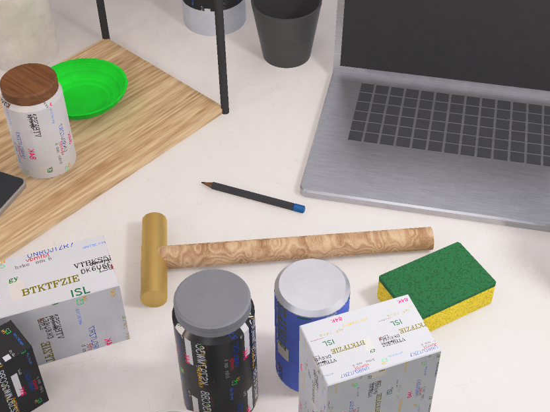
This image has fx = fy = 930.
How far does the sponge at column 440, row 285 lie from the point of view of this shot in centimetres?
About 91.9 cm.

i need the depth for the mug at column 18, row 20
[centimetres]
Roughly 117.6 cm.

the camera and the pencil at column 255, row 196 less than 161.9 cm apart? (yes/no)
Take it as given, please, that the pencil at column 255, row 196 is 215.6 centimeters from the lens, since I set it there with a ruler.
no

